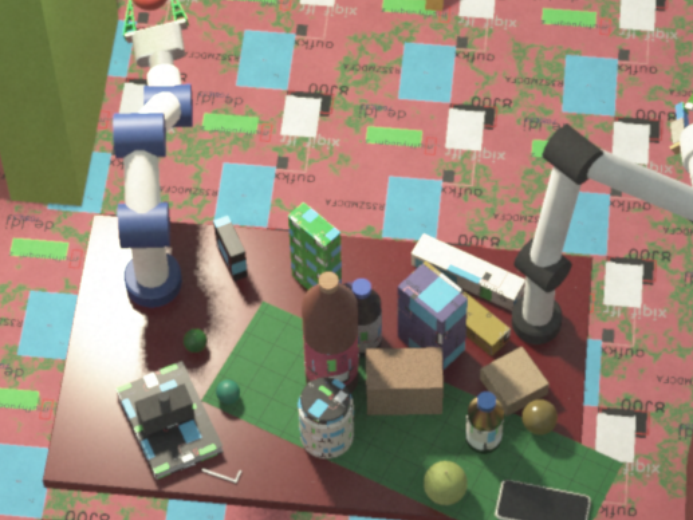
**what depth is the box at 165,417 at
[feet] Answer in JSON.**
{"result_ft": 12.4}

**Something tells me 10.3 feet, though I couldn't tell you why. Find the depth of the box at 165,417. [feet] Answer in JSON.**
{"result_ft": 12.4}

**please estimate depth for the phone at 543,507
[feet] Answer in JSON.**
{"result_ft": 12.3}

